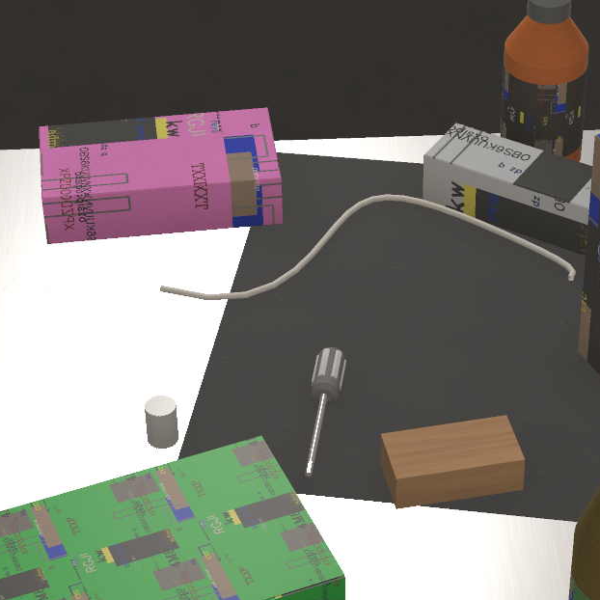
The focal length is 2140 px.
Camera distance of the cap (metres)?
~1.32 metres.

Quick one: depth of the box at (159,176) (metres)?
~1.49 metres.

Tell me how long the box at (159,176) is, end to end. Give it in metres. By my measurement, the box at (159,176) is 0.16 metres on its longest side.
0.16 metres.

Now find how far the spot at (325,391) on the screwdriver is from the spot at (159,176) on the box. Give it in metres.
~0.23 metres.

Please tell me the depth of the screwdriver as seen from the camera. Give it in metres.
~1.31 metres.

